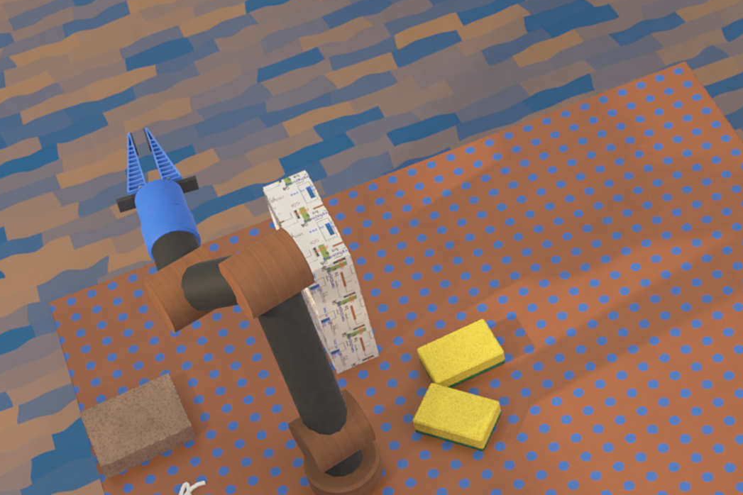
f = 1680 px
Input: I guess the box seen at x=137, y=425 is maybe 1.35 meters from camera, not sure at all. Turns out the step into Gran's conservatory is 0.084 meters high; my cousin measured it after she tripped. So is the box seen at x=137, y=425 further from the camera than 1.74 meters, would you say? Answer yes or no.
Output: yes
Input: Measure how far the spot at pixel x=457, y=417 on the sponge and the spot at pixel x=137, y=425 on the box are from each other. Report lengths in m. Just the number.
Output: 0.41
